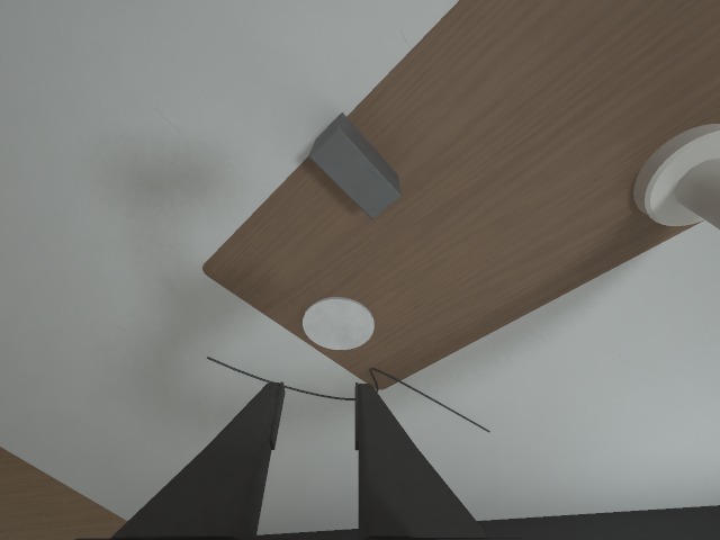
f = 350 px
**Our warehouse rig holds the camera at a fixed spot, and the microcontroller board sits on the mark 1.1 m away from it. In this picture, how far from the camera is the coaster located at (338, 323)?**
Roughly 0.448 m from the viewpoint.

